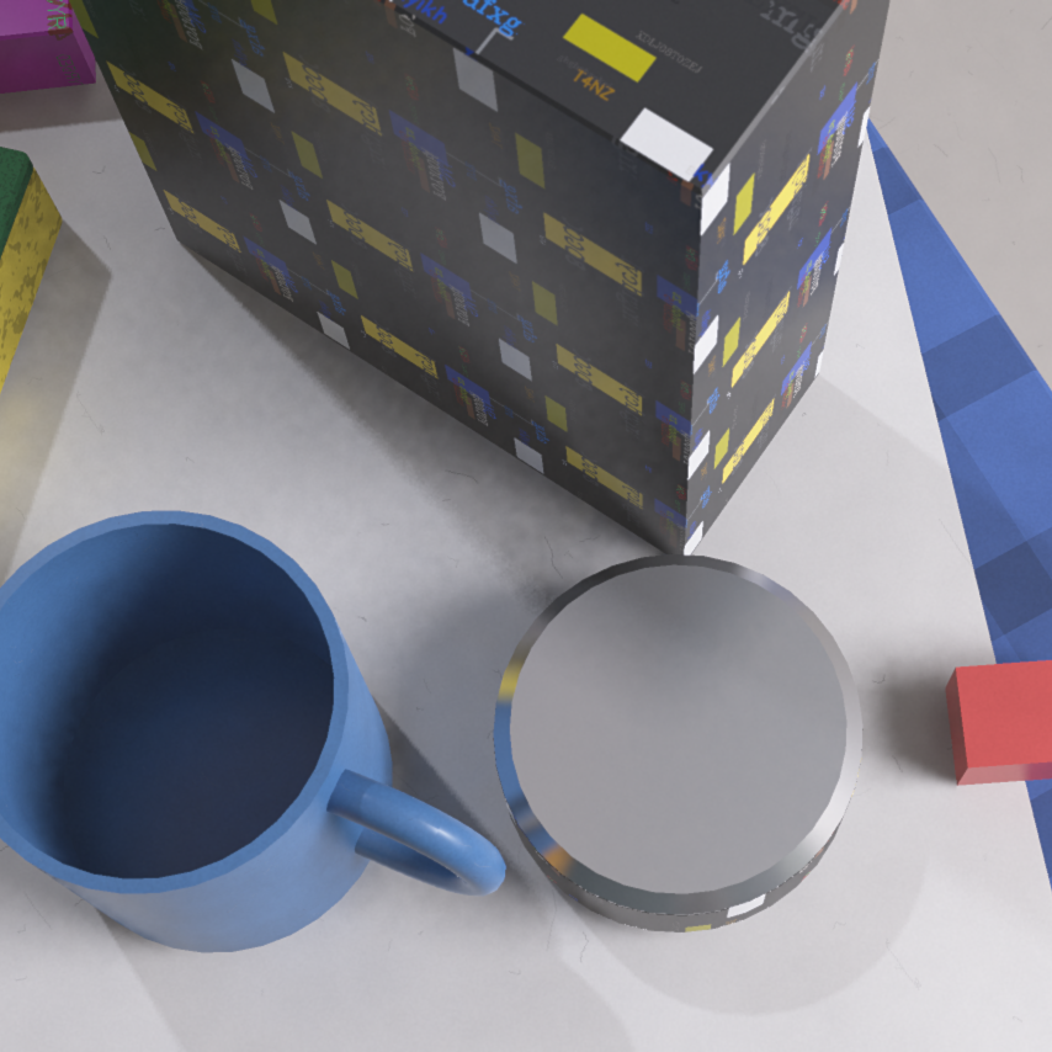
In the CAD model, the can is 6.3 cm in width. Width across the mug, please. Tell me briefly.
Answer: The width across the mug works out to 5.6 cm.
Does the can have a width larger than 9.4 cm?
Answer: No.
